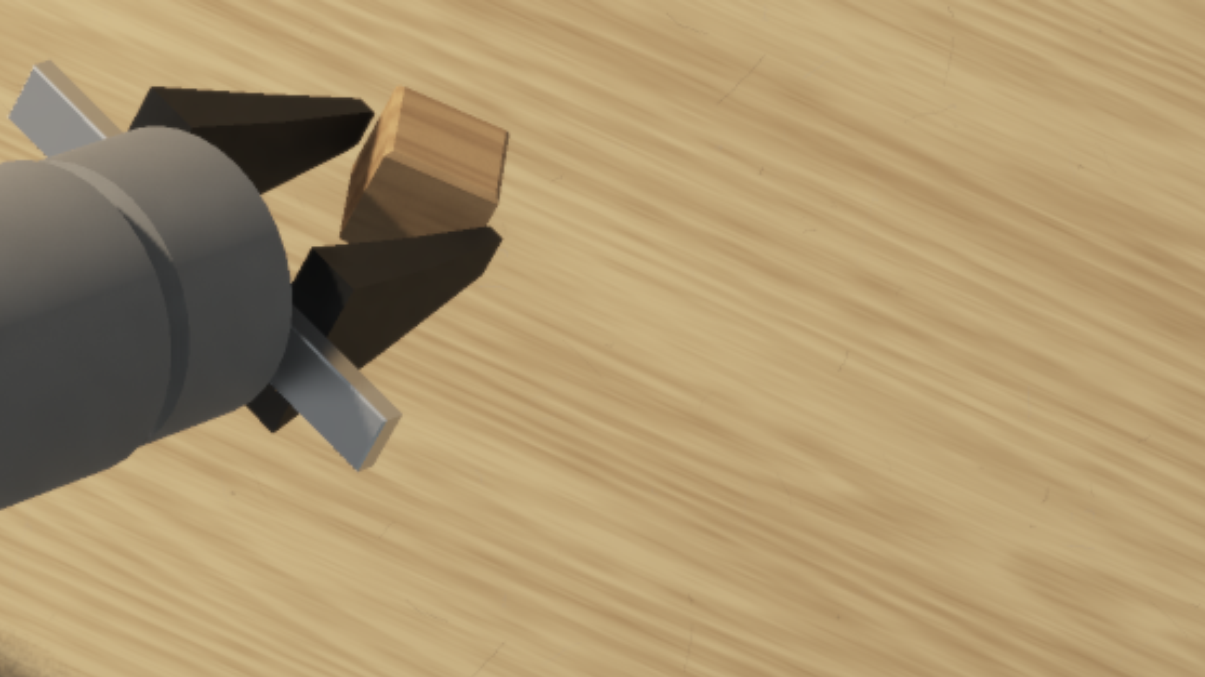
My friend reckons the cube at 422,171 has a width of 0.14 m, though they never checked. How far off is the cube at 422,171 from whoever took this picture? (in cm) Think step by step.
Actual size ≈ 3.2 cm
Opposite edges: (357, 156), (492, 214)
Size in pixels = √((492 − 357)² + (214 − 156)²) = 147 px
Focal length ≈ 6760 px
Depth = focal length × actual size ÷ size in pixels = 6760 × 3.2 ÷ 147 = 147.2 cm
